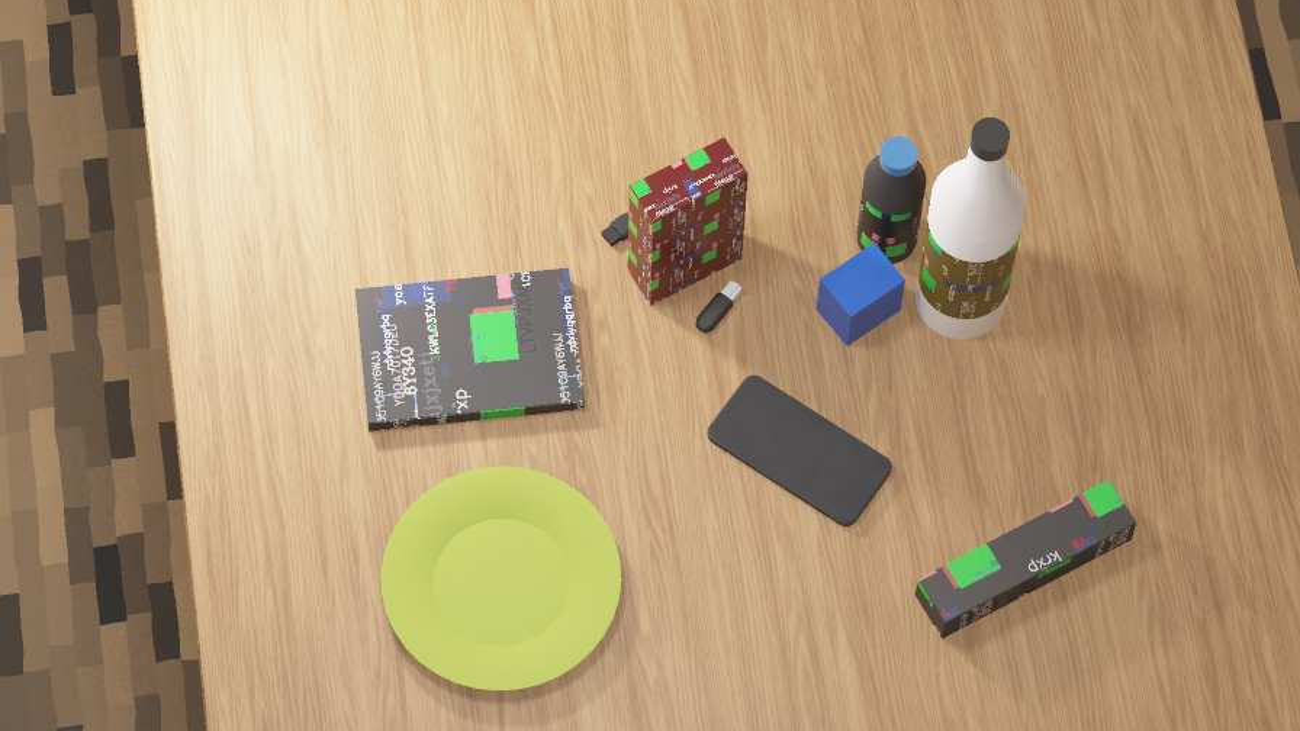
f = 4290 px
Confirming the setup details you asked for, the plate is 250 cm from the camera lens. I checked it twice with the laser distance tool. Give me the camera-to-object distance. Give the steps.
Distance from the camera ~ 250.0 cm (from the question)
There's nothing to calculate: the depth is 250.0 cm.
